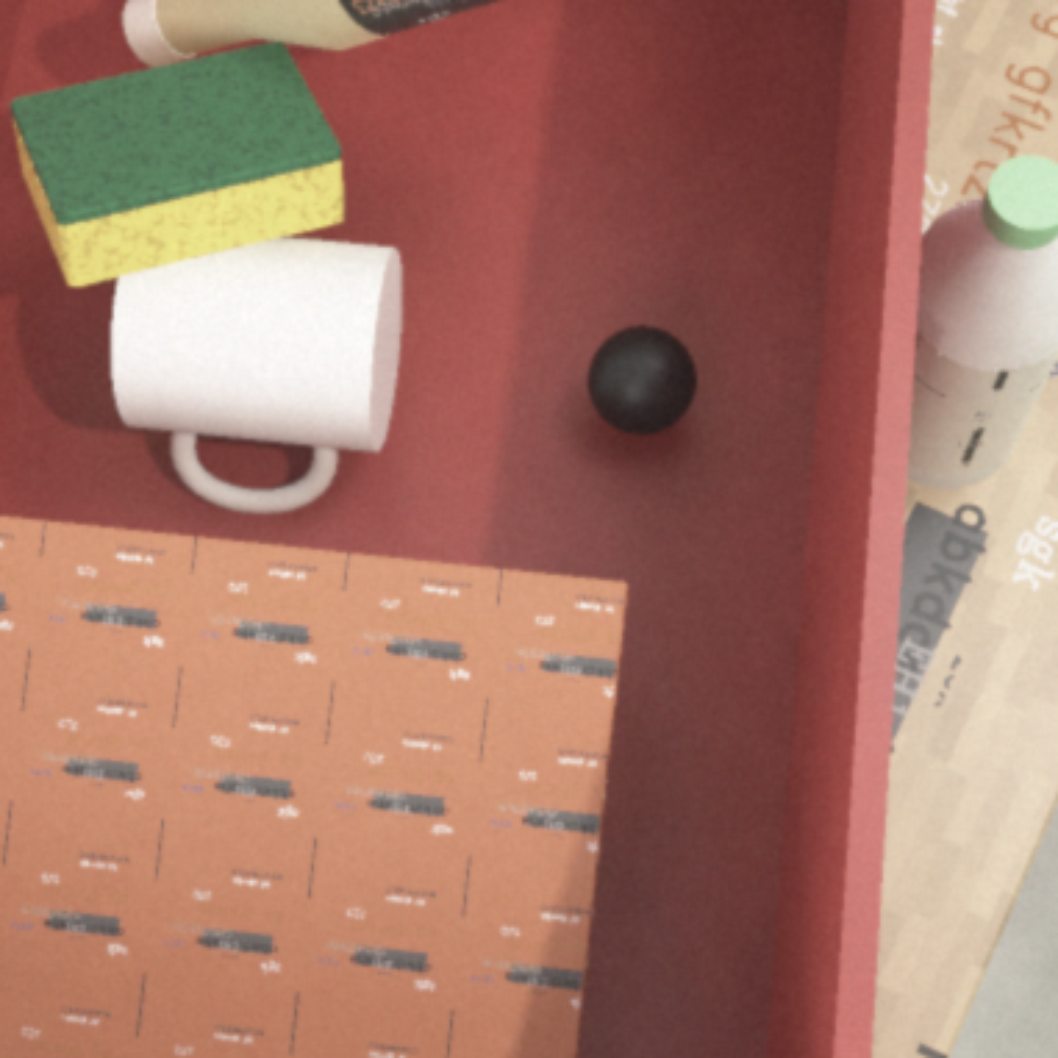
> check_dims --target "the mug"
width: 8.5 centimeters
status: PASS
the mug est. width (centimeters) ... 8.5
